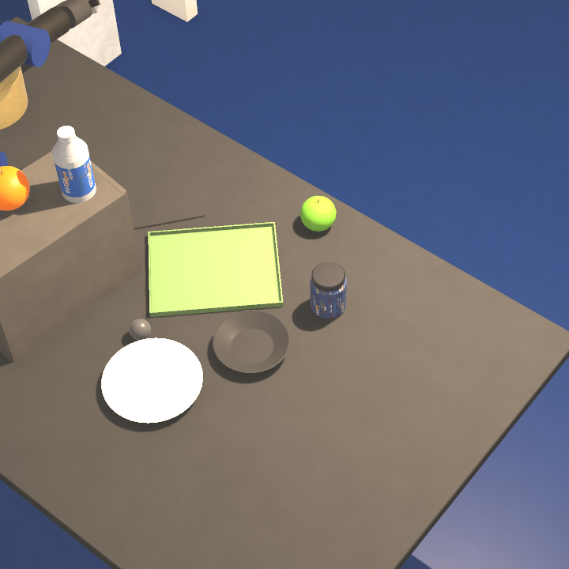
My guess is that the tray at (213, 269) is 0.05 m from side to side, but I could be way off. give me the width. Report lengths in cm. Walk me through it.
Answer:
Depth ≈ 238.0 cm
Opposite edges: (149, 274), (278, 264)
Apparent span = sqrt((278 - 149)^2 + (274 - 264)^2) = 129 px
Focal length ≈ 1220 px
True span = depth * apparent span / focal length = 238.0 * 129 / 1220 = 25.2 cm
